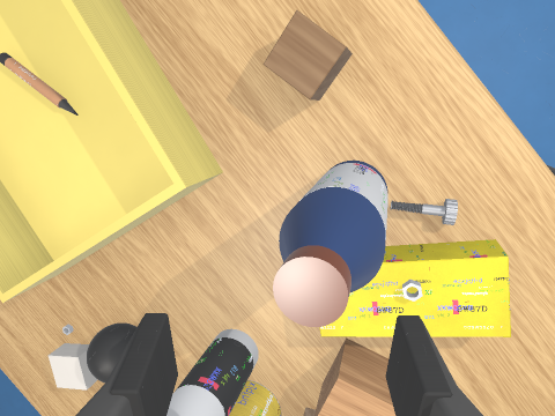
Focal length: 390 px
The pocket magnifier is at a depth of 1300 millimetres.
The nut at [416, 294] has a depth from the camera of 283 millimetres.
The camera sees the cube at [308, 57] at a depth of 263 millimetres.
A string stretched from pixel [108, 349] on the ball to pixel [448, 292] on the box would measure 300 millimetres.
